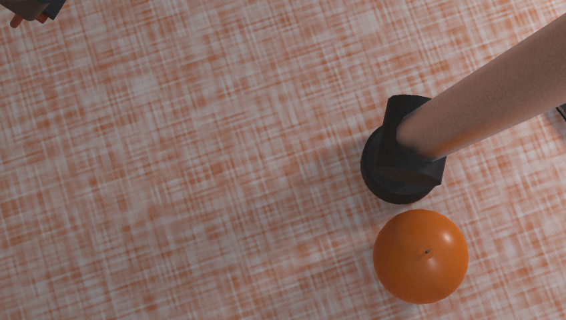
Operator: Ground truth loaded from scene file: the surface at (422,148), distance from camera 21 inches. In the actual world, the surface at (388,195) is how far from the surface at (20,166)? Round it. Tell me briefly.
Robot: Straight line: 11 inches.
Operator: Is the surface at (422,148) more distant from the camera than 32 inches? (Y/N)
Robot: N
